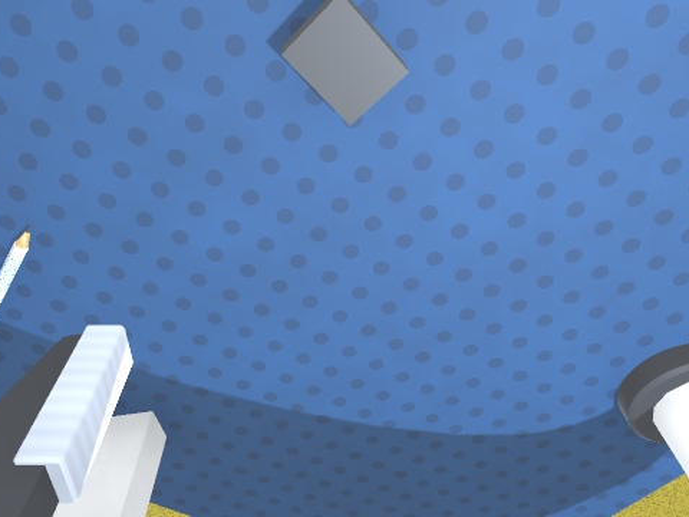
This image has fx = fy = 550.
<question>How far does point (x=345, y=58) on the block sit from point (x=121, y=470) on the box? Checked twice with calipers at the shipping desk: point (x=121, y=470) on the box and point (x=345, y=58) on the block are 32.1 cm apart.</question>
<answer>32.1 cm</answer>
